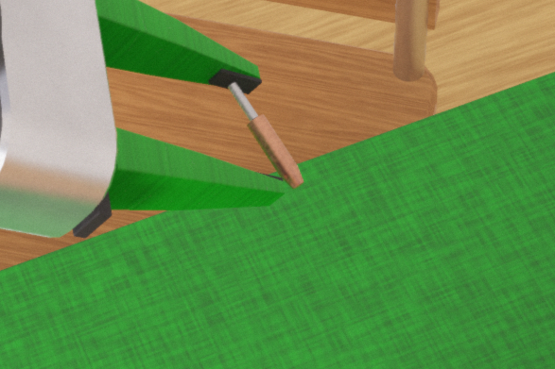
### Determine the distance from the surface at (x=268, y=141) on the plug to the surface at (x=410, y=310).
They're about 232 mm apart.

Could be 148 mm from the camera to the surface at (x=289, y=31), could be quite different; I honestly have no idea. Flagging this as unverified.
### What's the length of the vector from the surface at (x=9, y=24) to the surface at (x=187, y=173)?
approx 89 mm

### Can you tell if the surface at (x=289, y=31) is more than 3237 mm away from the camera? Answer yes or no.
No

